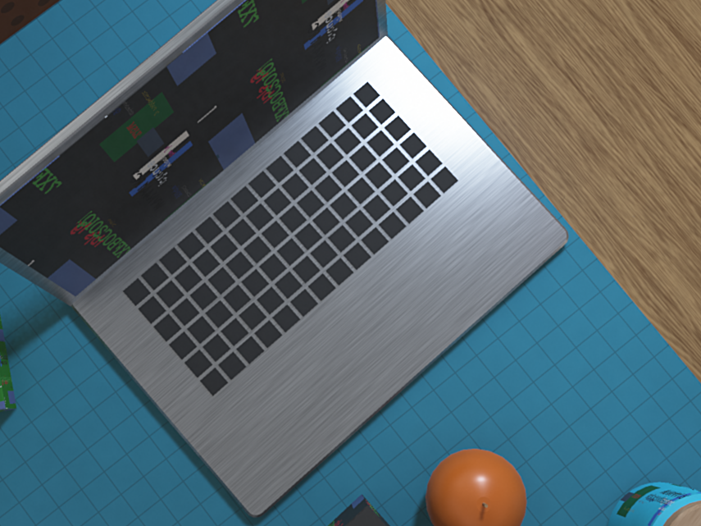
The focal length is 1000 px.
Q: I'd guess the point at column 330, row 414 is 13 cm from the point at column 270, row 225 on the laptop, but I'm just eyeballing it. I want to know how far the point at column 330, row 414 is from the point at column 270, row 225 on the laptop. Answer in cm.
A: 15.9
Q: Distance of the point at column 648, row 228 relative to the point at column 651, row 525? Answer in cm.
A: 98.1
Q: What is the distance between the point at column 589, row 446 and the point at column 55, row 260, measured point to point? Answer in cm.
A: 44
